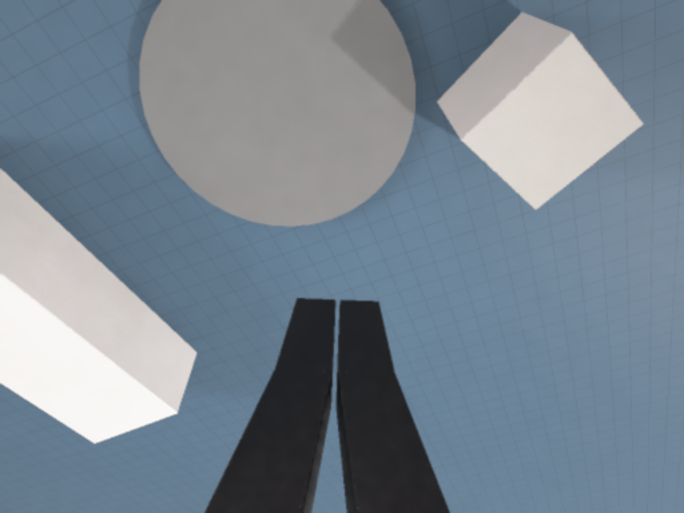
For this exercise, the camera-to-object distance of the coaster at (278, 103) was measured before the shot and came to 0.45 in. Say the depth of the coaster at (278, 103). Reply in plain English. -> That 0.45 in doesn't fit this picture. I'd estimate 6.5 in.
